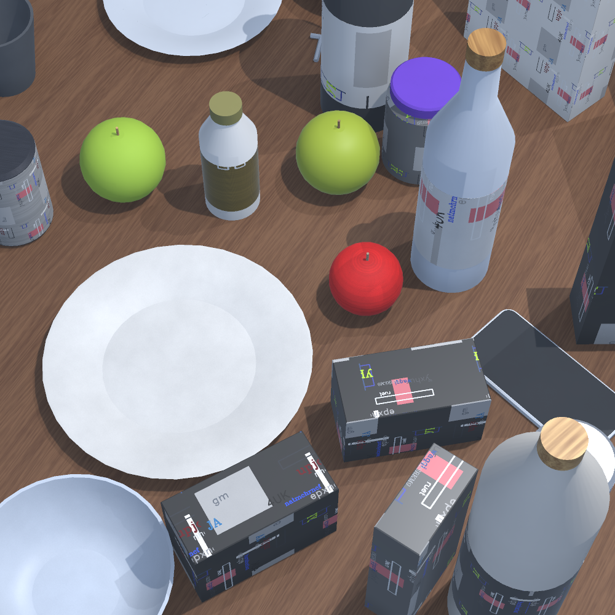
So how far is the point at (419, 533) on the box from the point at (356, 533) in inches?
about 7.4 inches
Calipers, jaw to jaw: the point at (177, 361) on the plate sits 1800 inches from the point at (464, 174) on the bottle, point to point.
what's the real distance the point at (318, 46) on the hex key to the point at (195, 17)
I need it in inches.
about 5.6 inches
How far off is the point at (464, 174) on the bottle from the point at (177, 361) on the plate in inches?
Roughly 12.5 inches. The 1800 inches figure must have the wrong number or unit.
